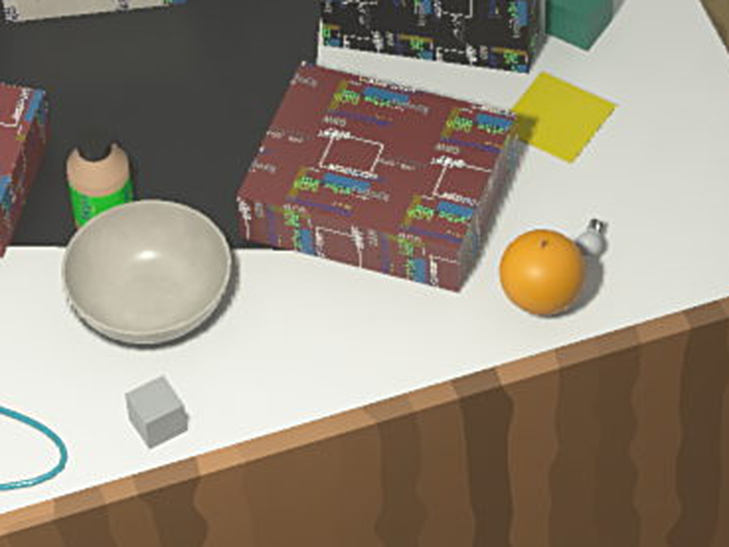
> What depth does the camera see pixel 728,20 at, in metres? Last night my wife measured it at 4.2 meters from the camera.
4.2
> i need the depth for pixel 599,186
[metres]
3.08
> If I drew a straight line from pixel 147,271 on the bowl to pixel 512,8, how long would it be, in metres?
0.4
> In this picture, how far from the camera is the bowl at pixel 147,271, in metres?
3.04
